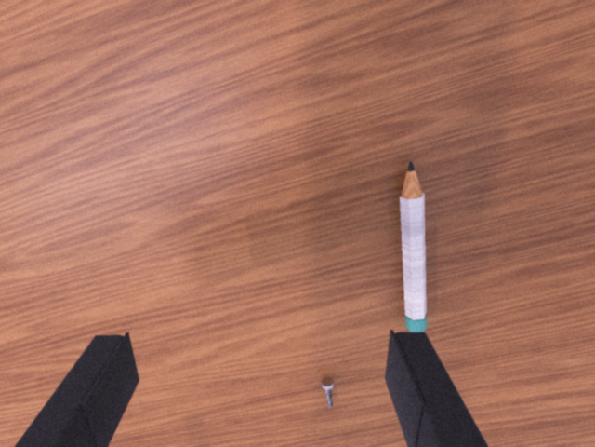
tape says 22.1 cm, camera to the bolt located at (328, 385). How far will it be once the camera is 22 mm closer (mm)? 199
